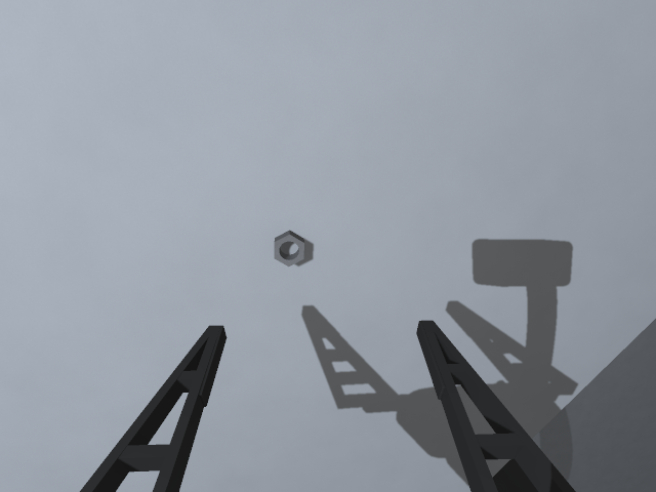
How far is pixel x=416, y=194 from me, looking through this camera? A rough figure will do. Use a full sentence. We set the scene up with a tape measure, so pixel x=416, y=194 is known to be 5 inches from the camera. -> The distance from the camera to pixel x=416, y=194 is 5 inches.
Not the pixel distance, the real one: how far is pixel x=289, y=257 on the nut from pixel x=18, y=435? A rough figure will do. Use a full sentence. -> The distance from pixel x=289, y=257 on the nut to pixel x=18, y=435 is 6 inches.
